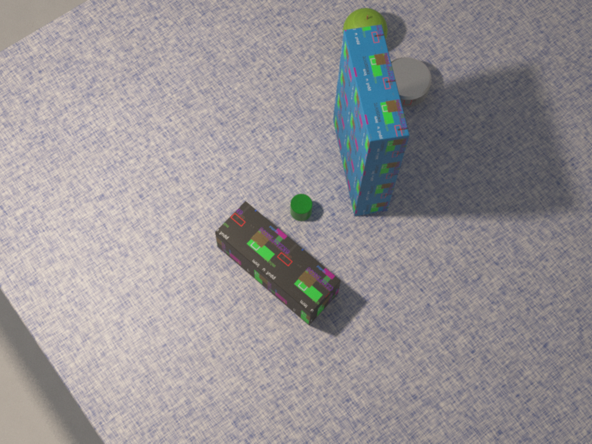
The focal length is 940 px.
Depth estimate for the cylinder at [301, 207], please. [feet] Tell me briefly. That's 5.1 feet.
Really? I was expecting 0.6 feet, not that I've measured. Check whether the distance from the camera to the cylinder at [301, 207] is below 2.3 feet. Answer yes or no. no
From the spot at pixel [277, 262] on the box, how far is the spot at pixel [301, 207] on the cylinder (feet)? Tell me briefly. It's about 0.4 feet.
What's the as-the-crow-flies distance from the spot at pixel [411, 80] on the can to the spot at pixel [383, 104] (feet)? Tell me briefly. 1 foot or so.
